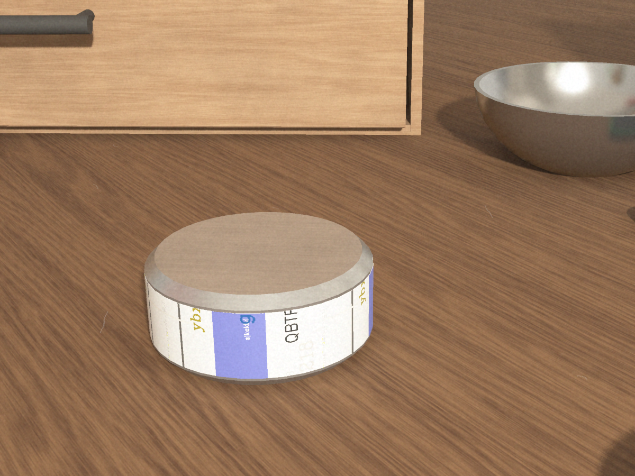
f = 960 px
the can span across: 81 mm.
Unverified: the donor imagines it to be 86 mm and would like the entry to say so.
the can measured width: 81 mm.
